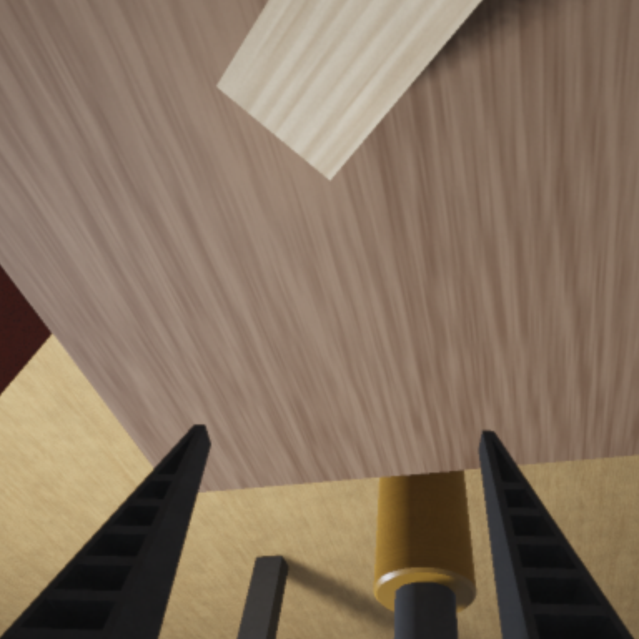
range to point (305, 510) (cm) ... 166.4
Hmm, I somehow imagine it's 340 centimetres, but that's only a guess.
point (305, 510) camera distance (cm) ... 166.4
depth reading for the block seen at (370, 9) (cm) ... 15
